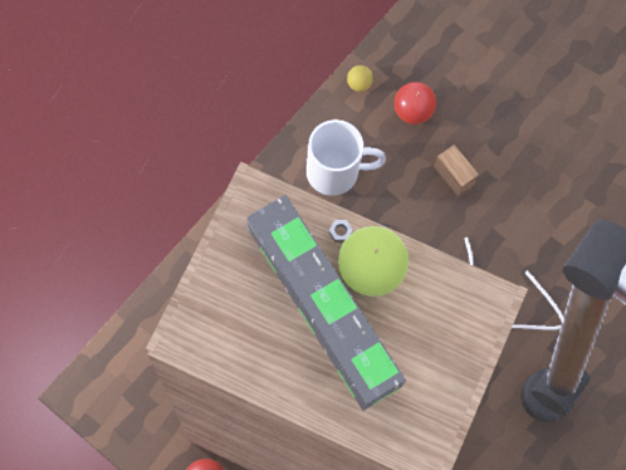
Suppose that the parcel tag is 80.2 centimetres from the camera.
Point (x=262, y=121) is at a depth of 278.9 centimetres.
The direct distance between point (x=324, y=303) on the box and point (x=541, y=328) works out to 75.1 centimetres.
